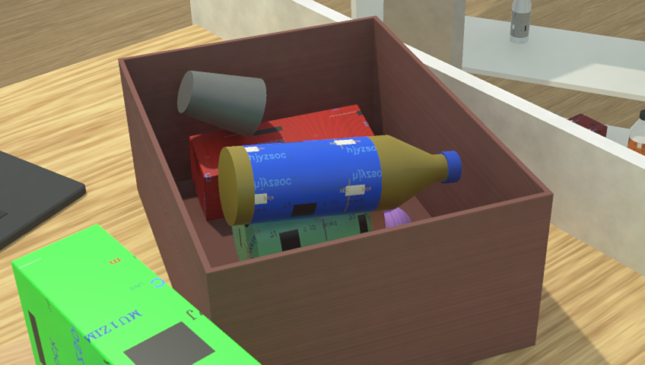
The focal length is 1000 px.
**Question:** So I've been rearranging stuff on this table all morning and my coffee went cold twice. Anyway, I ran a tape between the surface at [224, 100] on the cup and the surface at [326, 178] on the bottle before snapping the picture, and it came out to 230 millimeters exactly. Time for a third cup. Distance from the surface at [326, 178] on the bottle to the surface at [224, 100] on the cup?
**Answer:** 230 millimeters.

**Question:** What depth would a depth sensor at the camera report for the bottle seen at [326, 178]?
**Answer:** 868 millimeters.

